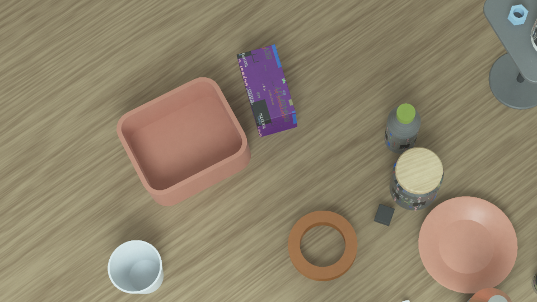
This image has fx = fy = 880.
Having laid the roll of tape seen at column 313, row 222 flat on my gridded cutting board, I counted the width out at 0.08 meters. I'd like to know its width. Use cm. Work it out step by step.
Real size = 8.0 cm, as given
There's nothing to calculate: the width is 8.0 cm.
